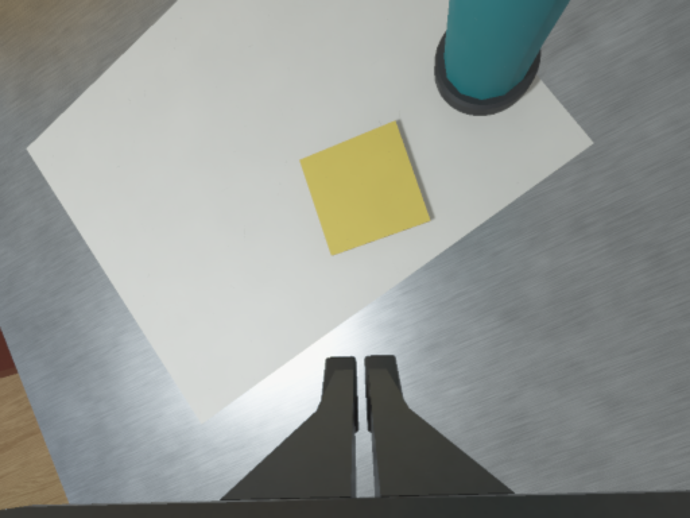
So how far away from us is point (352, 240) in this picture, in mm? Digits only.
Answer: 388
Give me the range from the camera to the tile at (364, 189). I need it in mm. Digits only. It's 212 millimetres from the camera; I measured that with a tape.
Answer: 212
